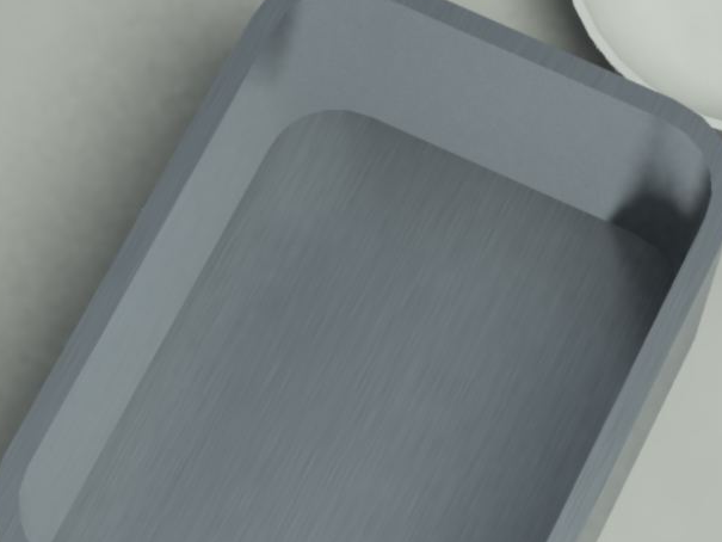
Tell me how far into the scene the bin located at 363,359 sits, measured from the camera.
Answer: roughly 104.5 cm
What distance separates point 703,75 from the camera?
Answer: roughly 108.8 cm
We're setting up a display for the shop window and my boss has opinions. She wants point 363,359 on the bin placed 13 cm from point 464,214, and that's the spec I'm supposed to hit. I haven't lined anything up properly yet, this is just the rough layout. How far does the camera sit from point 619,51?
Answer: roughly 107.4 cm
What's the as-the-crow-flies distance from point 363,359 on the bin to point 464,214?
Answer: roughly 5.7 cm
